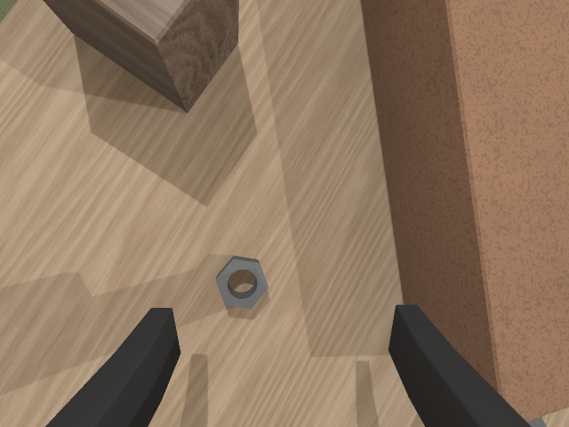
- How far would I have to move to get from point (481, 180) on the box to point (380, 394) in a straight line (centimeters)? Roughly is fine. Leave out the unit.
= 11
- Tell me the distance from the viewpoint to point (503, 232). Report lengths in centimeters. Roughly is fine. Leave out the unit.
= 9
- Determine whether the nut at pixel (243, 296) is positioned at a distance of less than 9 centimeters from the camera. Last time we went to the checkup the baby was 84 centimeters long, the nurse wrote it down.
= No.
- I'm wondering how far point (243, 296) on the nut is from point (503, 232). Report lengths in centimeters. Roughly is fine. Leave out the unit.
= 10
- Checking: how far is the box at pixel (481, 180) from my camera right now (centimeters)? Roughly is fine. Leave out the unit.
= 9
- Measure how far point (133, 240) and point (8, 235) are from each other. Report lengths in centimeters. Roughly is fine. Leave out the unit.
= 5
